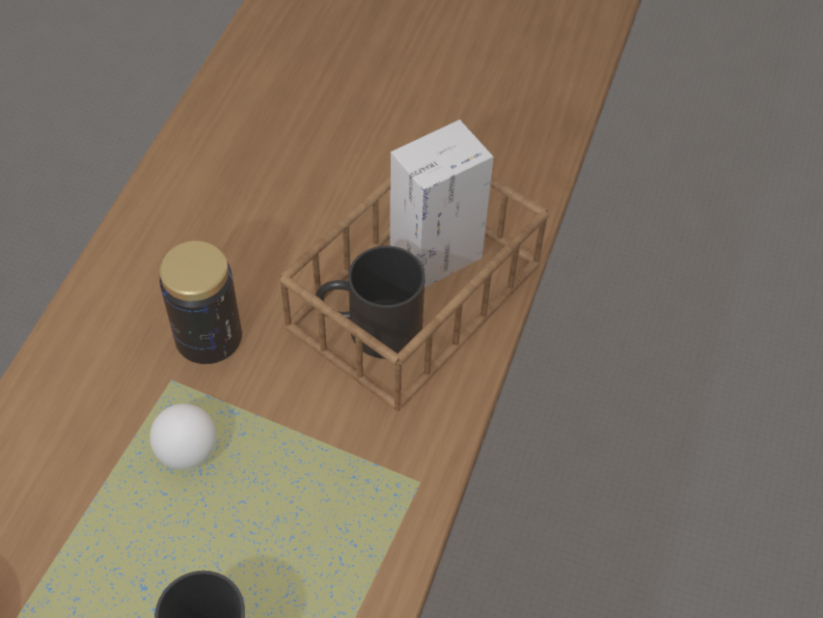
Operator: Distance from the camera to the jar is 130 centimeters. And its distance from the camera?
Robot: 130 centimeters
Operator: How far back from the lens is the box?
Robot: 133.9 centimeters
